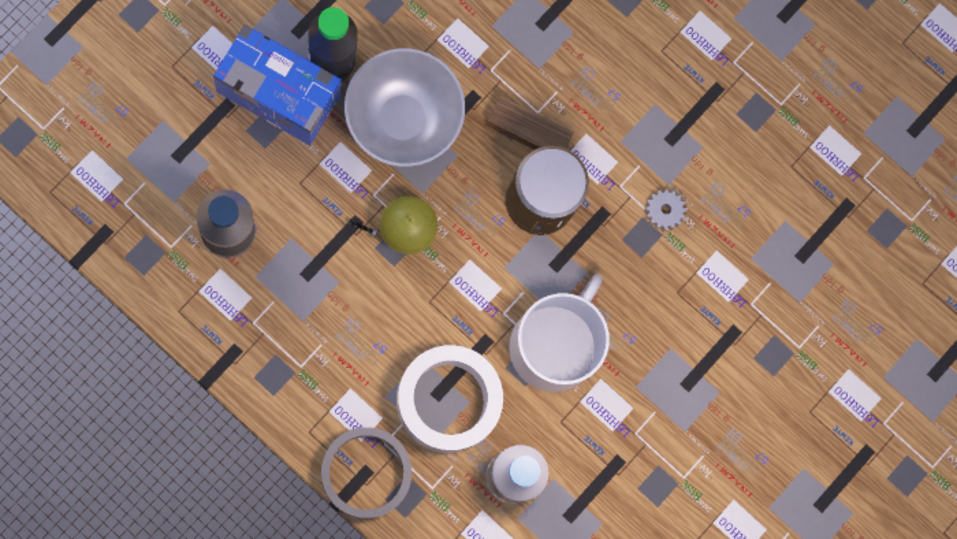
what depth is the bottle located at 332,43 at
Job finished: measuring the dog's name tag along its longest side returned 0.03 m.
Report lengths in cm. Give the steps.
Actual size ≈ 4.8 cm
Edge pixels: (308, 41), (356, 45)
Size in pixels = √((356 − 308)² + (45 − 41)²) = 48 px
Focal length ≈ 1910 px
Depth = focal length × actual size ÷ size in pixels = 1910 × 4.8 ÷ 48 = 191.0 cm
